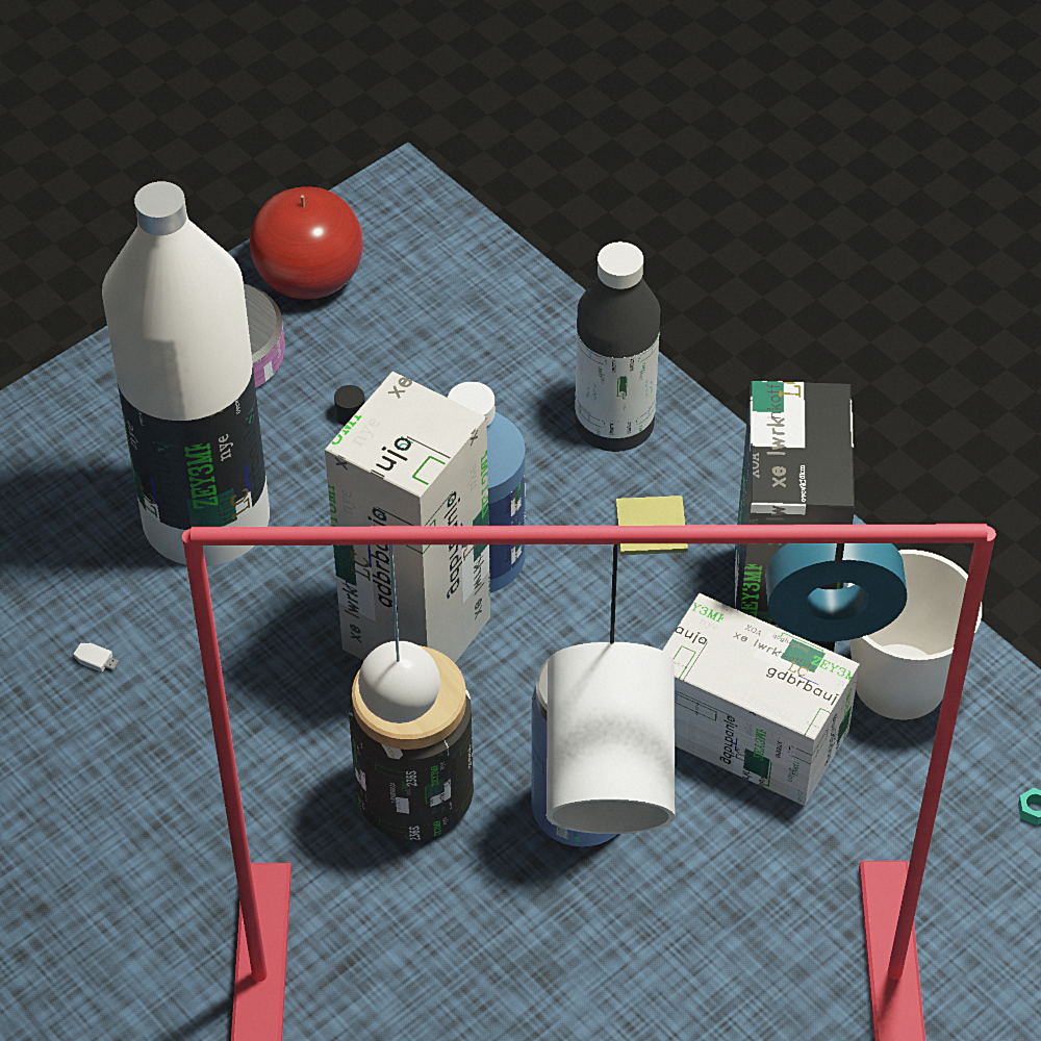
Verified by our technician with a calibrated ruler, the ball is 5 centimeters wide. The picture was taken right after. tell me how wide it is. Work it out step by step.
Real size ≈ 5.0 cm (your figure)
No estimate is needed, so the answer is 5.0 cm.
